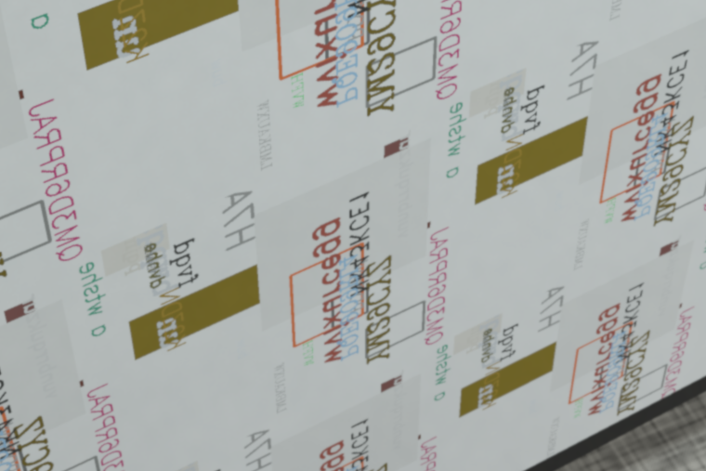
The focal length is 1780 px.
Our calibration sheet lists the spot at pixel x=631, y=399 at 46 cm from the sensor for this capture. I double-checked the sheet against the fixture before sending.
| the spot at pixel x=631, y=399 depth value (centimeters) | 46 |
